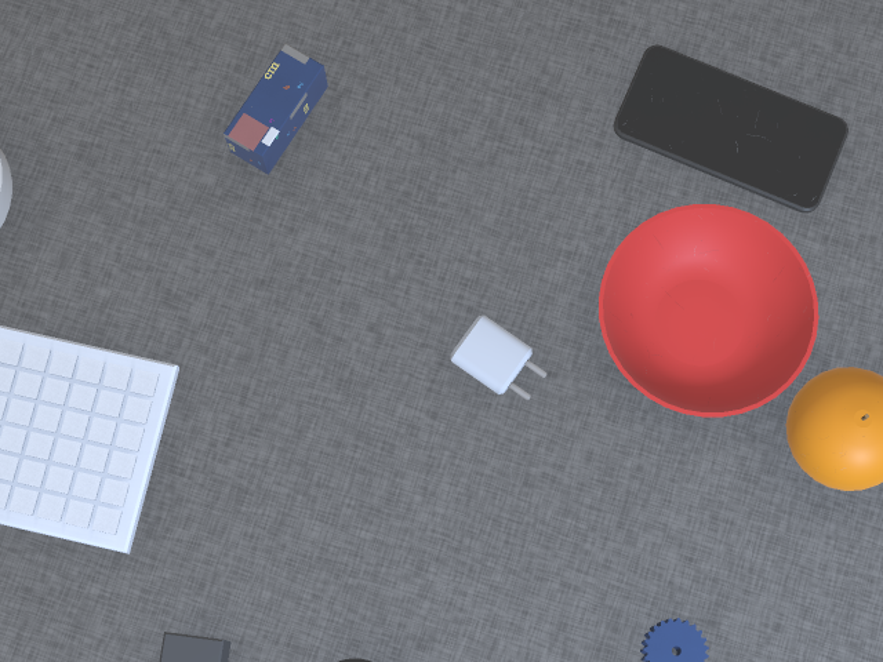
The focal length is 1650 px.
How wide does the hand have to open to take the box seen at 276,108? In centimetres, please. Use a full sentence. The box seen at 276,108 has a width of 4.2 cm.
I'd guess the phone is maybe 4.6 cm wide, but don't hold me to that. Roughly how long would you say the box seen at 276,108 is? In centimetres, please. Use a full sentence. The longest visible dimension of the box seen at 276,108 is 8.4 cm.
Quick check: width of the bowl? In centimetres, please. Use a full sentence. The span of the bowl from edge to edge is 14.5 cm.
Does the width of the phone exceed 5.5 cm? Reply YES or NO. YES.
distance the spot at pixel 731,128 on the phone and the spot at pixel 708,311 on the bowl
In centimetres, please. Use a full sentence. The vector from the spot at pixel 731,128 on the phone to the spot at pixel 708,311 on the bowl has a length of 13.2 cm.
